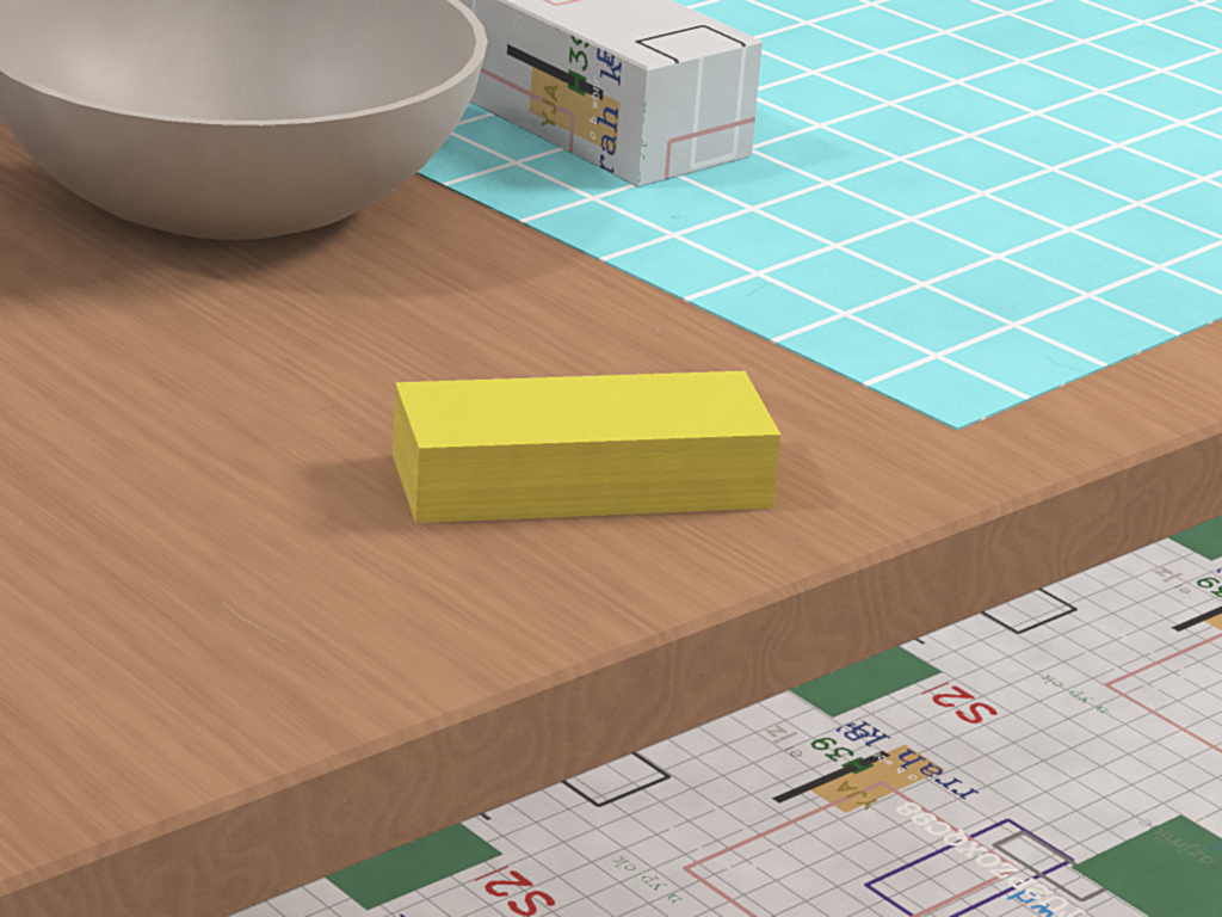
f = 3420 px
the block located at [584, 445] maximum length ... 9.1 cm.
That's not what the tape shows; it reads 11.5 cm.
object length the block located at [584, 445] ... 11.5 cm.
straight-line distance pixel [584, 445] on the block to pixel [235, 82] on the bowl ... 31.3 cm.
